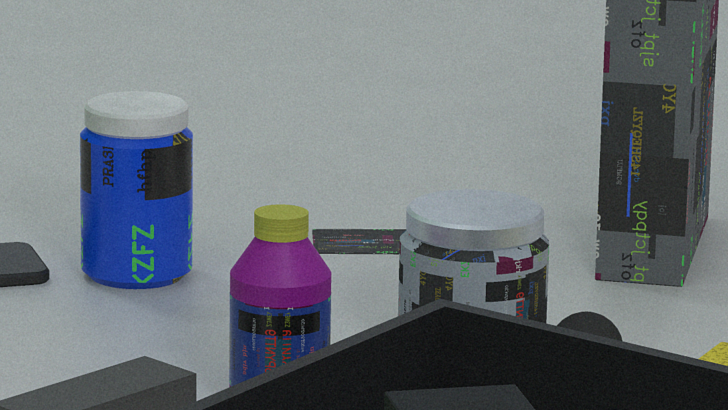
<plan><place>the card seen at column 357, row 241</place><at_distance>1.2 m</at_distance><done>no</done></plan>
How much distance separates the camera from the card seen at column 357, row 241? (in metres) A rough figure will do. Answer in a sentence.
The depth of the card seen at column 357, row 241 is 2.1 m.
